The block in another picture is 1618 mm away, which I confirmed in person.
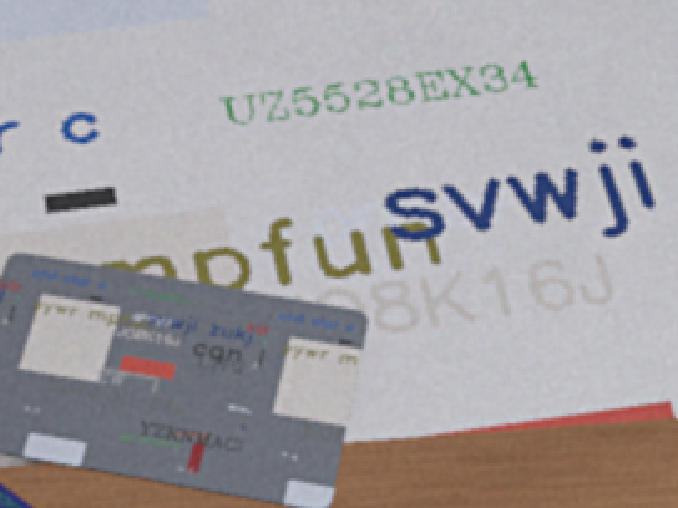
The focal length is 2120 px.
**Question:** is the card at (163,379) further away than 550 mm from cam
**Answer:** No.

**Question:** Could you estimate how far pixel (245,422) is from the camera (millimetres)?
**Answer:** 470 mm.

